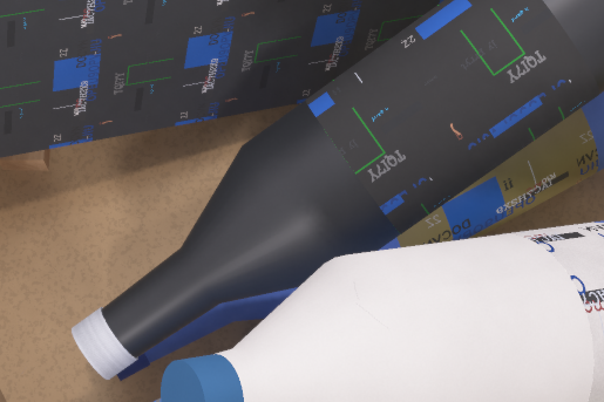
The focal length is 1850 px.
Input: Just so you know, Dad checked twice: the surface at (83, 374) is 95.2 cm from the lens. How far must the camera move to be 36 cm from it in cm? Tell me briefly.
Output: It works out to 59.2 cm.
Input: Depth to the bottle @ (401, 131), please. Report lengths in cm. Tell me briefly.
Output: It's 81.6 cm away.
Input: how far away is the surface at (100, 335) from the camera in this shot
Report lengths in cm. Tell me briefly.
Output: It's 84.9 cm away.
